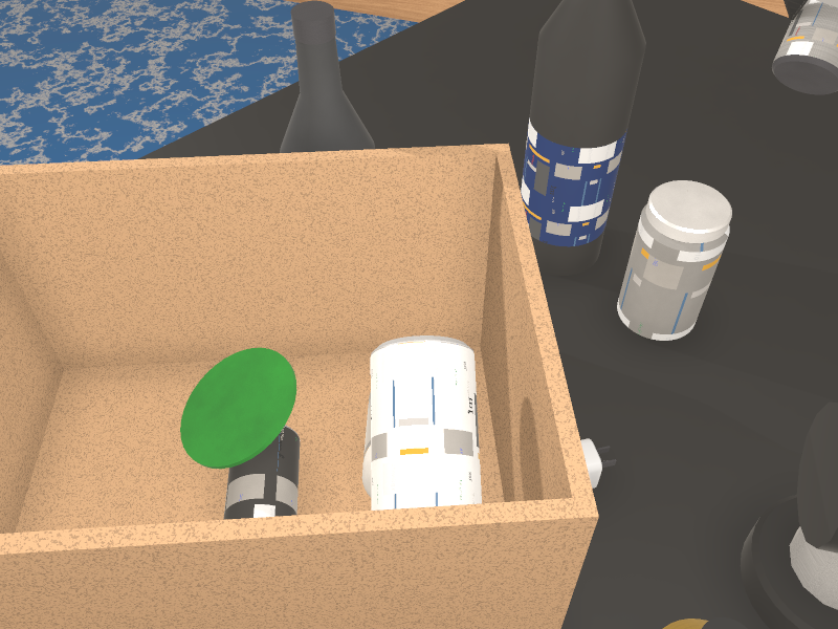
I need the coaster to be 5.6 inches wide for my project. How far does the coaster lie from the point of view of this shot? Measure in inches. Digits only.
24.2
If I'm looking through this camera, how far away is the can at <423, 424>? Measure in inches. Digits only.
17.9
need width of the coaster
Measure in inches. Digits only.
4.1
